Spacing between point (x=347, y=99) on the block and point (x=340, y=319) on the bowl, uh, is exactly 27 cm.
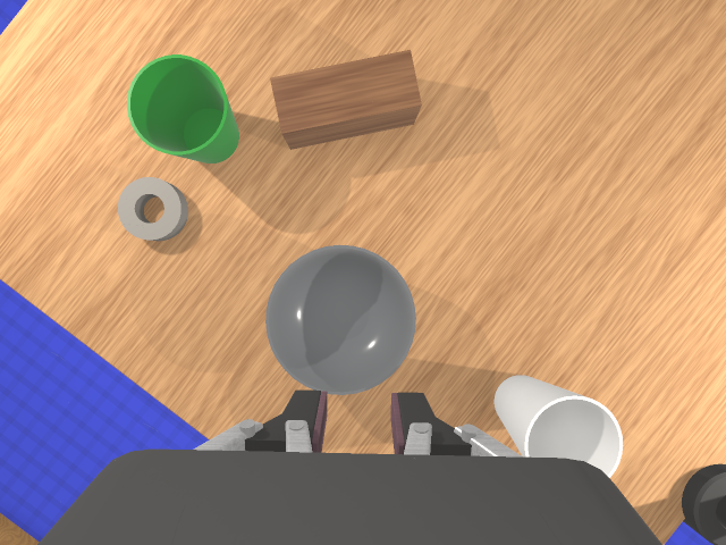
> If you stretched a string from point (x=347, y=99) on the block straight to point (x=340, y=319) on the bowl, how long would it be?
27 cm
